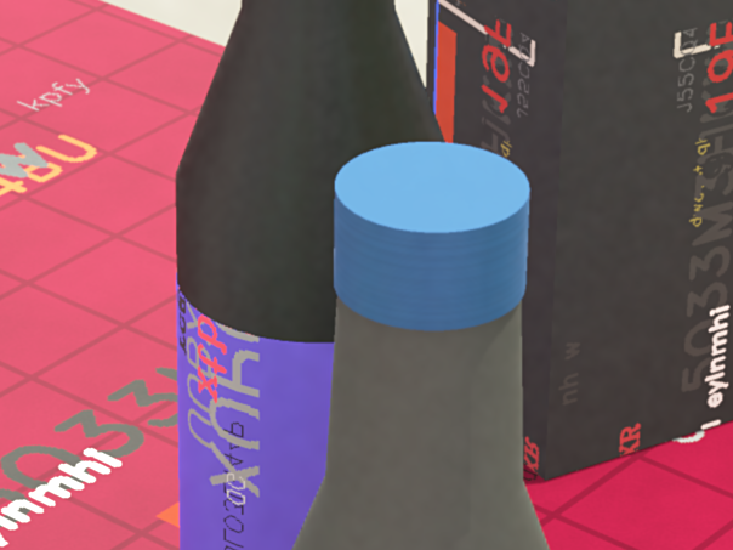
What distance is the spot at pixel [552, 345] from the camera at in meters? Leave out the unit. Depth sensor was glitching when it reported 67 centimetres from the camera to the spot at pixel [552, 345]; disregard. 0.871
